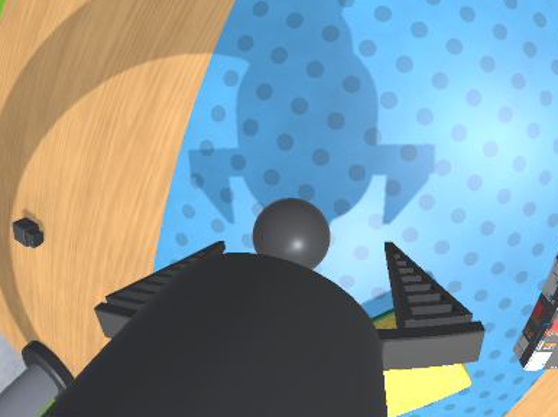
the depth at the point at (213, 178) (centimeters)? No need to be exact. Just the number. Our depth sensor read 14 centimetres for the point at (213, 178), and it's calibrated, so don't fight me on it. 14
